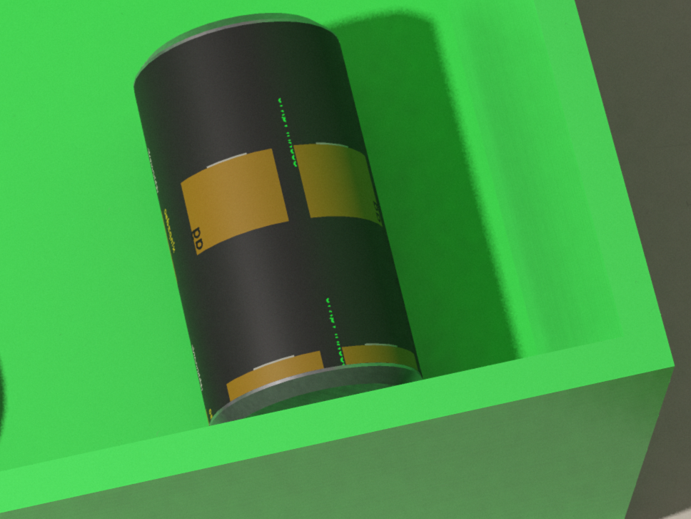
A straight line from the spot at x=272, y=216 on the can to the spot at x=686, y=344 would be 14.8 cm long.
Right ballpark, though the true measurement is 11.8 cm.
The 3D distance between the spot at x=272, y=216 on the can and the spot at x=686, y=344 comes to 11.8 cm.
